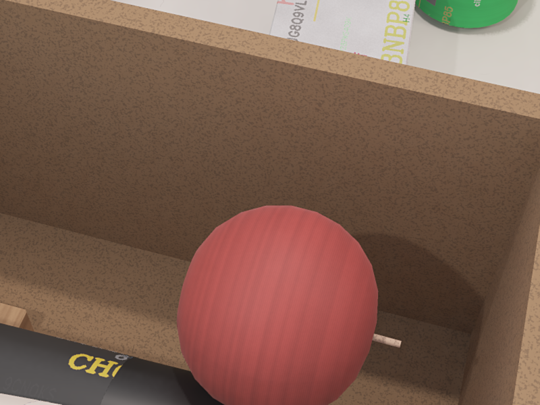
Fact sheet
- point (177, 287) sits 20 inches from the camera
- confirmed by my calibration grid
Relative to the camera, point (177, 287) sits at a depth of 20 inches.
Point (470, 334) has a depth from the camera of 20 inches.
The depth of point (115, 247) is 21 inches.
